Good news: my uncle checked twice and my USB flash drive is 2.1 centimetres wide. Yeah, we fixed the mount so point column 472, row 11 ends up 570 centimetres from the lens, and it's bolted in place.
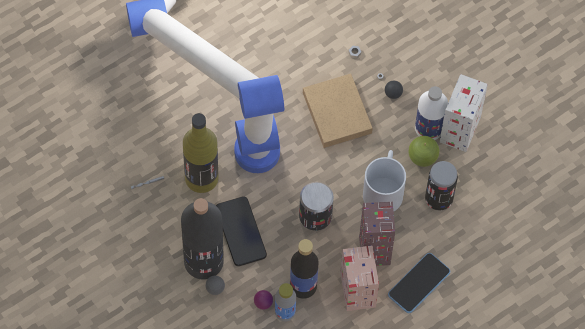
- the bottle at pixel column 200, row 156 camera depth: 529 centimetres.
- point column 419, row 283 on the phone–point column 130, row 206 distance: 73 centimetres.
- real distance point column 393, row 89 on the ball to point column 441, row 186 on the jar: 34 centimetres.
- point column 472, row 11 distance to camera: 570 centimetres.
